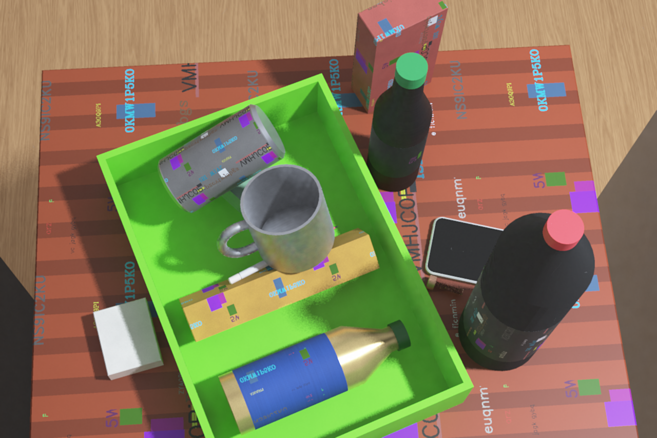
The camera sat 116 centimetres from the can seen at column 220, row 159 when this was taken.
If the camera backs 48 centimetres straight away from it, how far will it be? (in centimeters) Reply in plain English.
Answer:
Going by the figure you gave, it's 164 centimetres.
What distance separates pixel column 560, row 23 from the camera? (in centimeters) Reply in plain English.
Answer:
250.7 centimetres from the camera.
